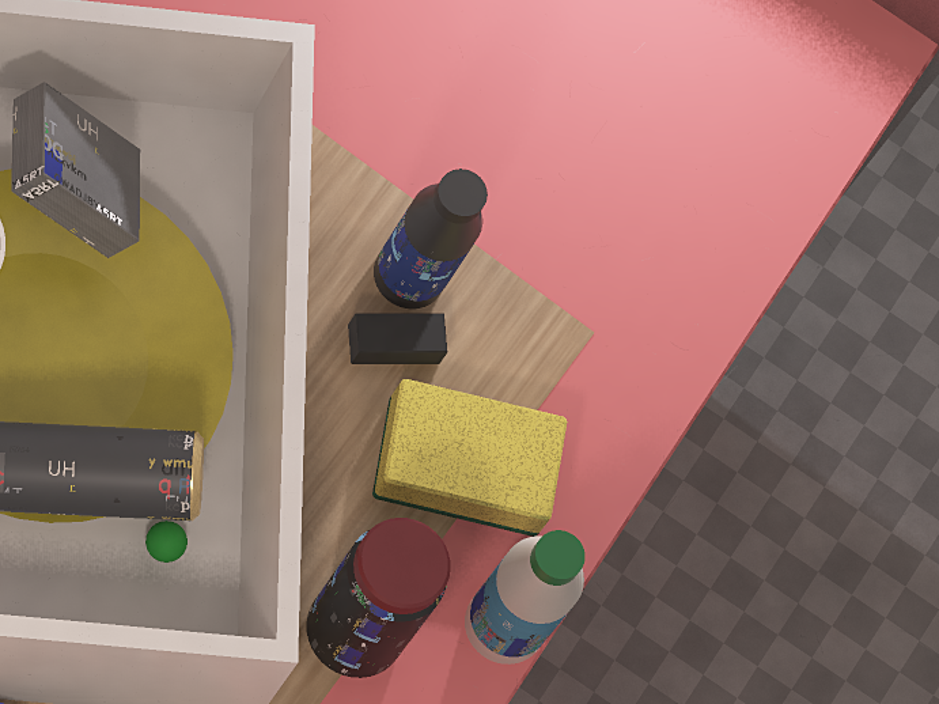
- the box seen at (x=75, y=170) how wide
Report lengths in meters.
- approx. 0.09 m
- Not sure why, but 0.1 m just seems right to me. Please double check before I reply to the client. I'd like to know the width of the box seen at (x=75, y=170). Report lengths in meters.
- approx. 0.09 m
